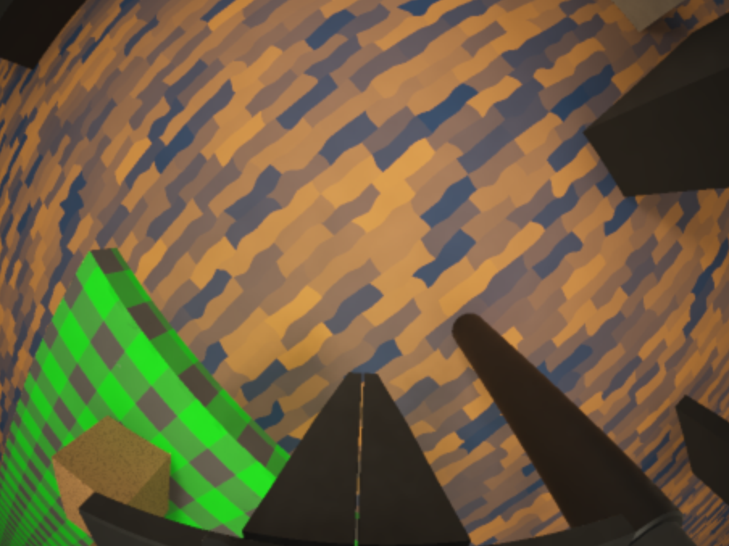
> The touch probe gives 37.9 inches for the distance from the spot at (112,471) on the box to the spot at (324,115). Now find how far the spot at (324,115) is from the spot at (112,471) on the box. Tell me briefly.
37.9 inches
